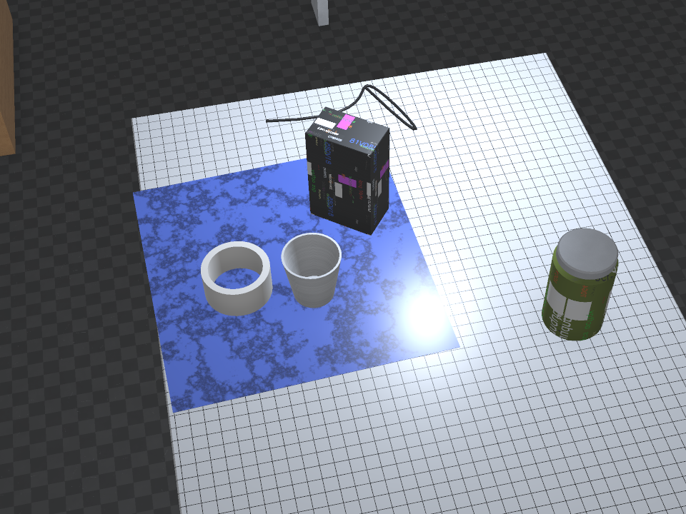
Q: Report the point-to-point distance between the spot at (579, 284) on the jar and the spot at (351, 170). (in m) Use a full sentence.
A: The vector from the spot at (579, 284) on the jar to the spot at (351, 170) has a length of 0.35 m.
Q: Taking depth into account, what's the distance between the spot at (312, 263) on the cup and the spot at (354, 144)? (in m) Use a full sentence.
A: The vector from the spot at (312, 263) on the cup to the spot at (354, 144) has a length of 0.18 m.
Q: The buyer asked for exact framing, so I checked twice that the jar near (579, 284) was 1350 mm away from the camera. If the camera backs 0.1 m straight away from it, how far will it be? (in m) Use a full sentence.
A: That would be 1.45 m.
